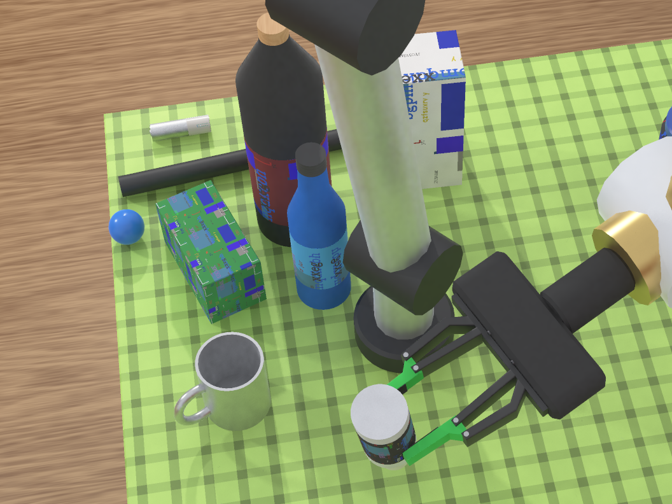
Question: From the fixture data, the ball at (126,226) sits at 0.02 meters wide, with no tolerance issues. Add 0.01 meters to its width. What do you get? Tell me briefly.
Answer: That comes to 0.03 meters.

